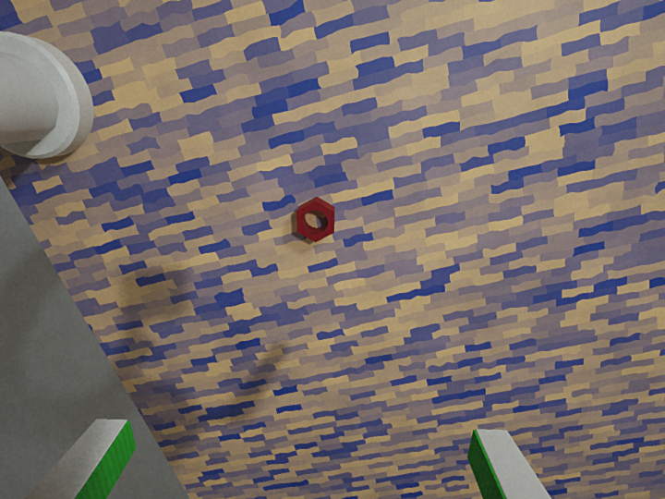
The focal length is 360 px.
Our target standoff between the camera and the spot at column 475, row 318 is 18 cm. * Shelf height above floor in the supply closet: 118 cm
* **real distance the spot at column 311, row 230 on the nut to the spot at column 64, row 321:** 156 cm
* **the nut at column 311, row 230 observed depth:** 32 cm
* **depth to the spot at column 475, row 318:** 36 cm
